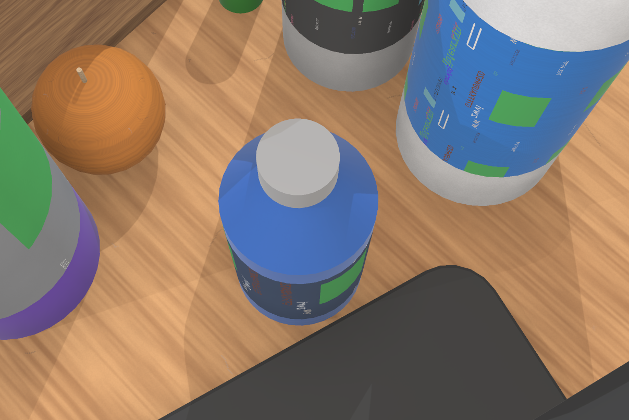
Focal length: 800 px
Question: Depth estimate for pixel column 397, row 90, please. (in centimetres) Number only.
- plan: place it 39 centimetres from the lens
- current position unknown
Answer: 45

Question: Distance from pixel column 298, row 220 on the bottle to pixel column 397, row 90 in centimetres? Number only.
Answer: 17.5

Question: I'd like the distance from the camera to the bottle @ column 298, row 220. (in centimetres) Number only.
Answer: 29.9

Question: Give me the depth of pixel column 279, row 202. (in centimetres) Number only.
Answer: 29.3

